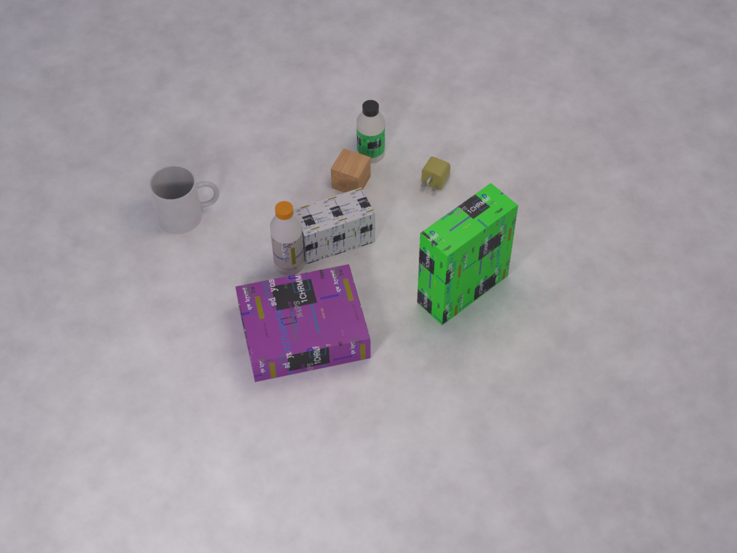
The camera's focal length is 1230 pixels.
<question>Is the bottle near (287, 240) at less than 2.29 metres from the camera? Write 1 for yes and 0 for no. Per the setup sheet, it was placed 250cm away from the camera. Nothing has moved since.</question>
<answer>0</answer>
